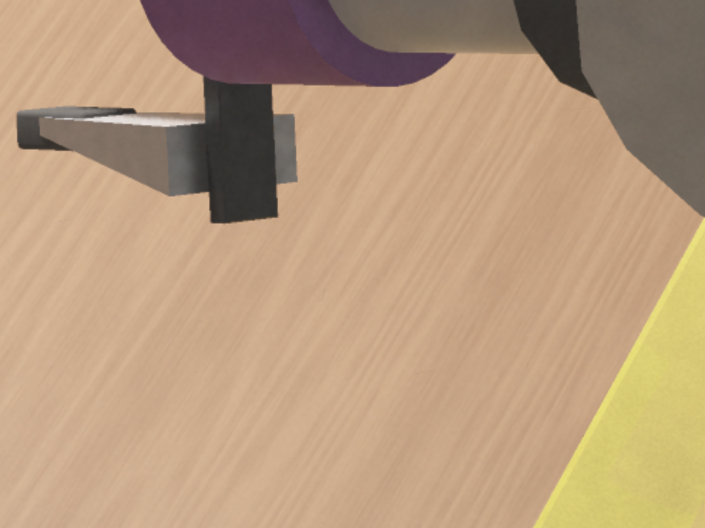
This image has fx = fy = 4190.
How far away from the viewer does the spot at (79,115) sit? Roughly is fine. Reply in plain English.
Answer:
Looks like 0.96 metres.
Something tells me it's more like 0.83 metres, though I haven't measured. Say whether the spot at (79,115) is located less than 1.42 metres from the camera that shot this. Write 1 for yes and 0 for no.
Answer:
1
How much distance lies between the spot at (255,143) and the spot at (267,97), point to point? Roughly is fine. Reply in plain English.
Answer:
Somewhere around 0.01 metres.
